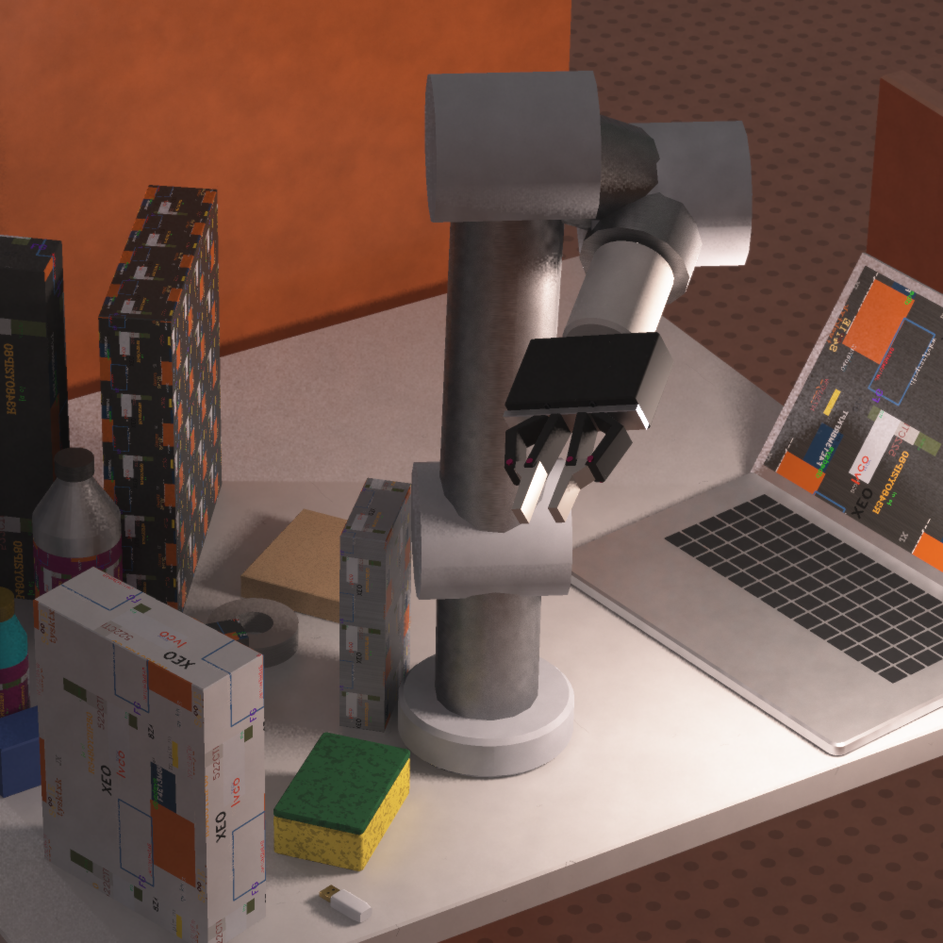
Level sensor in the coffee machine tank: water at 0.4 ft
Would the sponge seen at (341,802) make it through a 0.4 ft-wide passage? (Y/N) Y
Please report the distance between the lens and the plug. 9.3 ft
